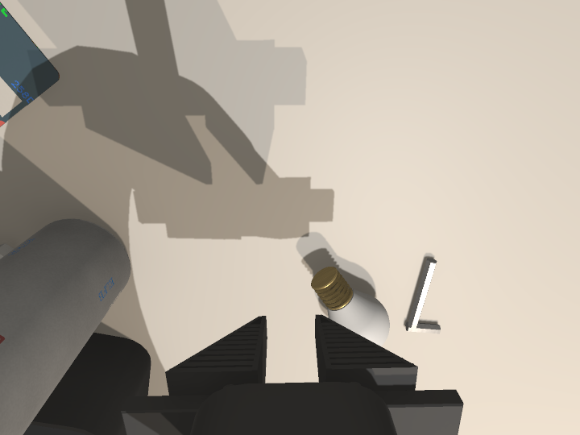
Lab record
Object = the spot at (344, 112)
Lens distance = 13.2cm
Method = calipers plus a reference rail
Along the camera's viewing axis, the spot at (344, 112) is 13.2cm out.
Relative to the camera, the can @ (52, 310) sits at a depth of 11cm.
